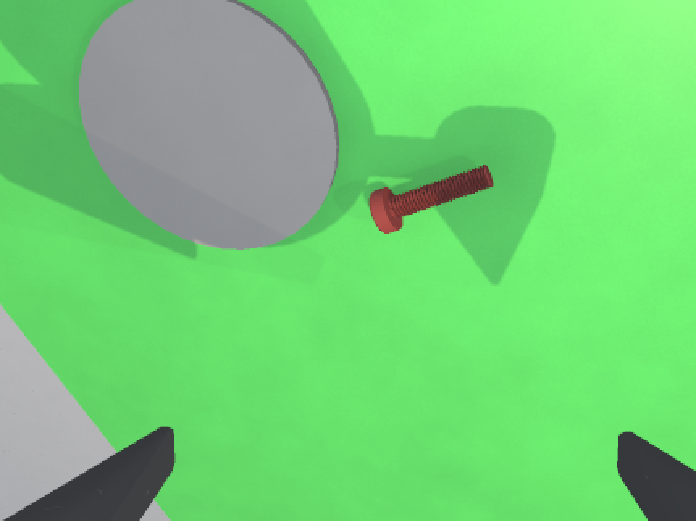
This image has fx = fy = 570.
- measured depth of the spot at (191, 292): 24.2 cm.
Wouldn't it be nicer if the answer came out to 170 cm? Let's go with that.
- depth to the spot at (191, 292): 24.2 cm.
